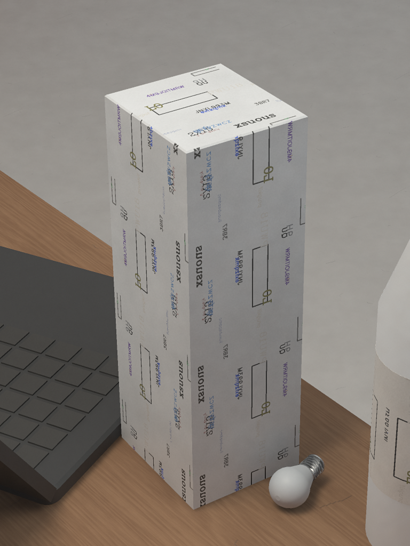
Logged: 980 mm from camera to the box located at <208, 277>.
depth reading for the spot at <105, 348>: 1218 mm
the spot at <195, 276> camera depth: 974 mm
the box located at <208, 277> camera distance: 980 mm
